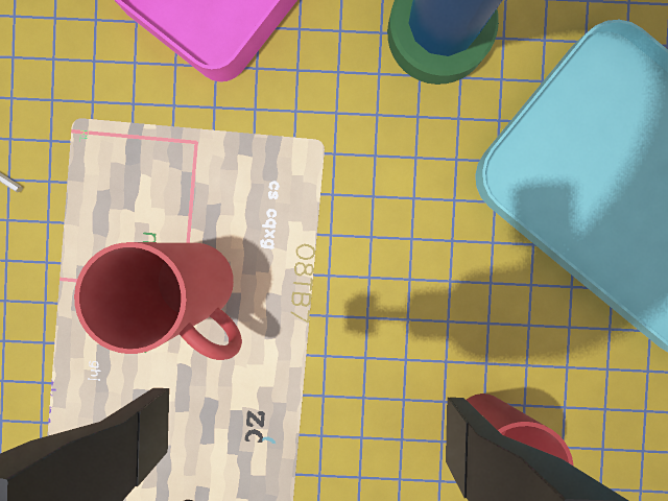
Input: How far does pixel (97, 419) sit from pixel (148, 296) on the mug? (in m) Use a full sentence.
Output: The straight-line distance between pixel (148, 296) on the mug and pixel (97, 419) is 0.13 metres.
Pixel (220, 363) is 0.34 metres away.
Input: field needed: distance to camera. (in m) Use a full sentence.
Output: The depth of pixel (220, 363) is 0.34 metres.
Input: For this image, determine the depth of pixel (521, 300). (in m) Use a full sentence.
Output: Pixel (521, 300) is at a depth of 0.339 metres.
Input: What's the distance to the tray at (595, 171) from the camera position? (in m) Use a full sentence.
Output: The camera is separated from the tray at (595, 171) by 0.334 metres.
